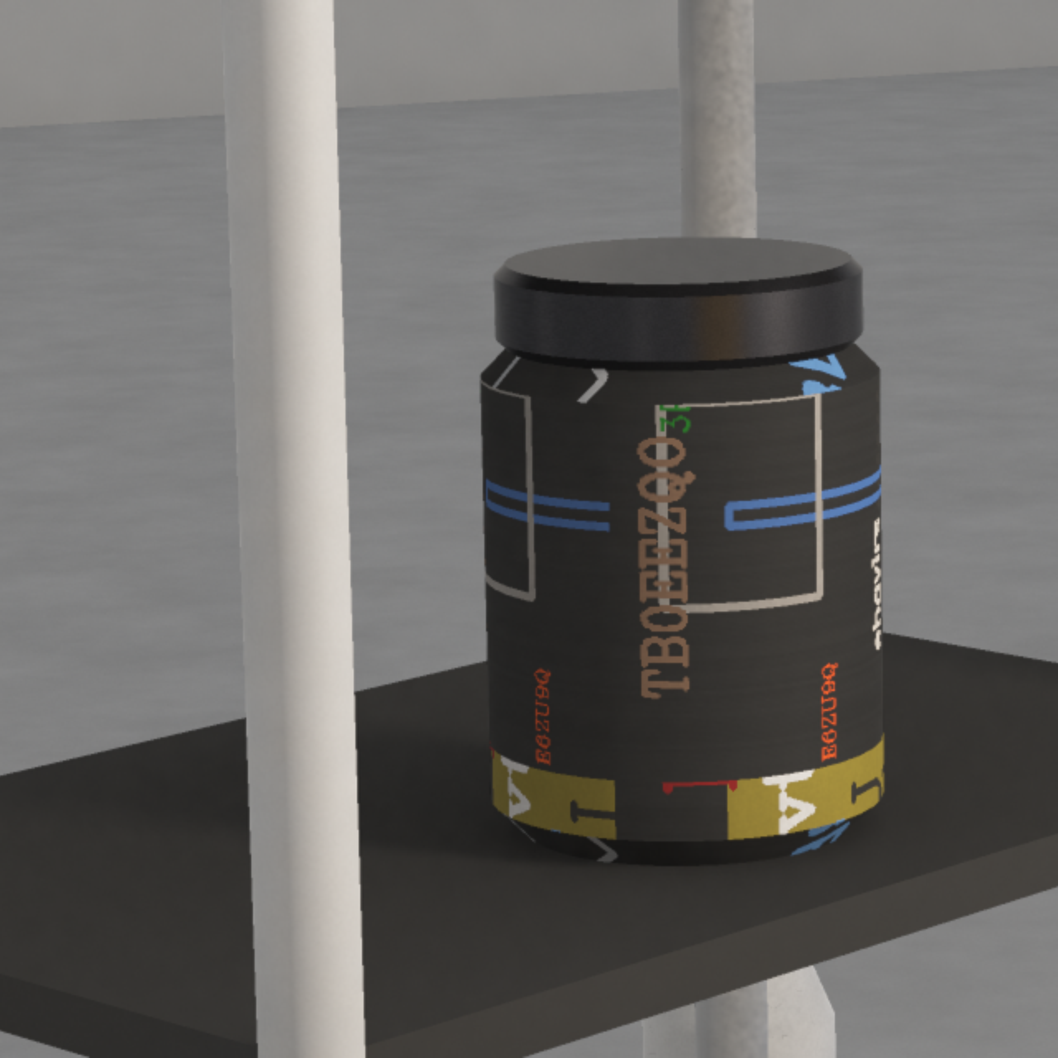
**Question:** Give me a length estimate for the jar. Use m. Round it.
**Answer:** approximately 0.11 metres

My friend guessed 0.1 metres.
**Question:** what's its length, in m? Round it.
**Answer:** approximately 0.11 metres

